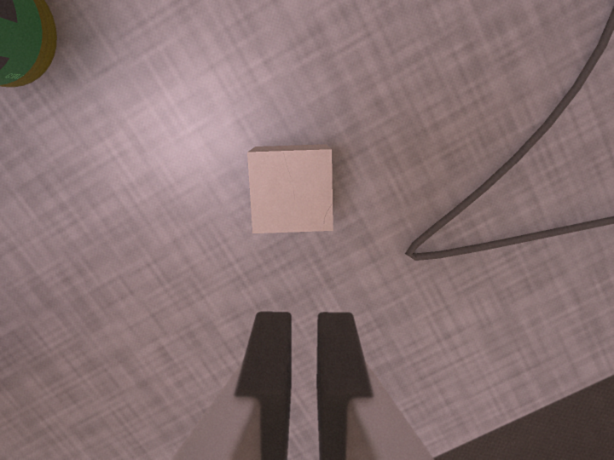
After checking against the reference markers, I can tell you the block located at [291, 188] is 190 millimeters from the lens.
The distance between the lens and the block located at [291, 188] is 190 millimeters.
